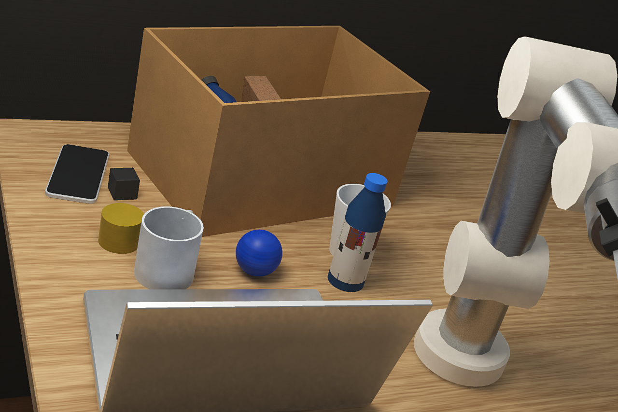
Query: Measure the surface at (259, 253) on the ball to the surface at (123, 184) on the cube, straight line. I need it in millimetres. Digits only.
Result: 259
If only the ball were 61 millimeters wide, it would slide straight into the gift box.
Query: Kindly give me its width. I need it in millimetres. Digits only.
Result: 65
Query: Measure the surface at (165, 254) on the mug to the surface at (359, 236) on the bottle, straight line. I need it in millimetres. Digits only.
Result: 270
